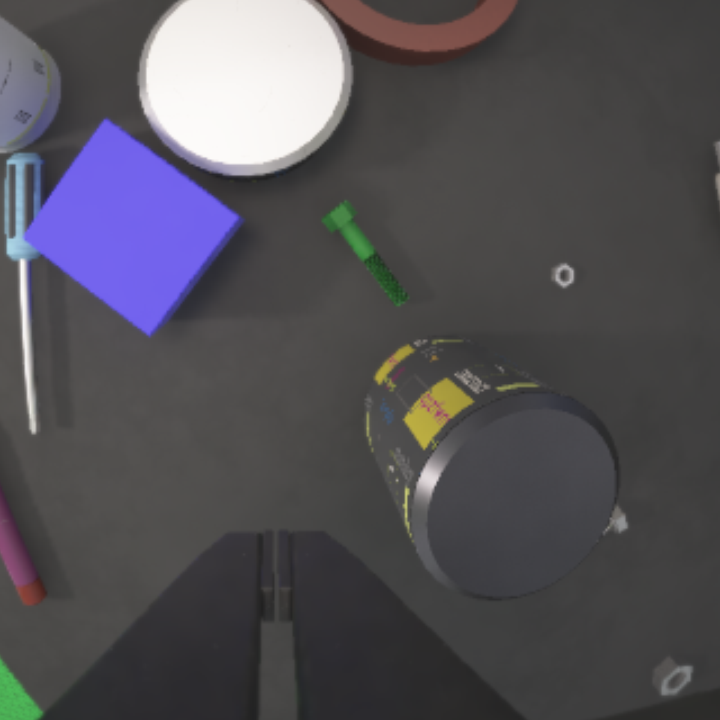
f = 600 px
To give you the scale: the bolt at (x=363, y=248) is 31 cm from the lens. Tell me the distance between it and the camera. 31 cm
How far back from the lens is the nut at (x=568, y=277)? 33.9 cm
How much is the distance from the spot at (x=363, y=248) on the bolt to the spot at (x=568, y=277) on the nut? 12.5 cm
